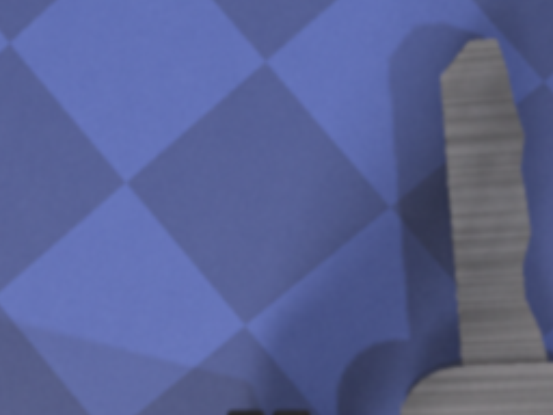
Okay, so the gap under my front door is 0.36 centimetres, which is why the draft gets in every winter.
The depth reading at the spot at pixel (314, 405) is 12.7 centimetres.
